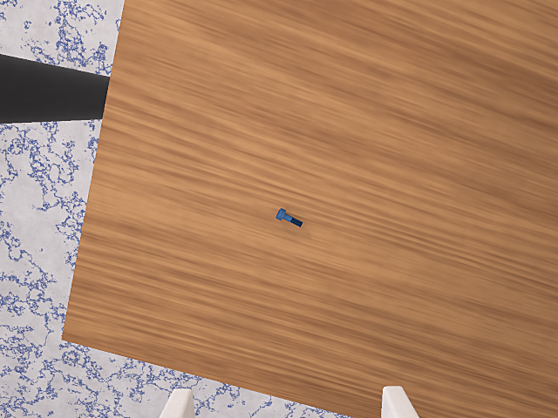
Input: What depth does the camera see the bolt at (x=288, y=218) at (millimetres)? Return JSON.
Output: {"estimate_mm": 332}
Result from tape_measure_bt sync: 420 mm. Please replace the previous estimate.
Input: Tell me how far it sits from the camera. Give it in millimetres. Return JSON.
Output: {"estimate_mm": 420}
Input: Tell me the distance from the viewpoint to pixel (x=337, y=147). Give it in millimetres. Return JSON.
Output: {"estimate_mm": 408}
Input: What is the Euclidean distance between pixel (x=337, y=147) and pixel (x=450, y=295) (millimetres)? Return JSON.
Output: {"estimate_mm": 253}
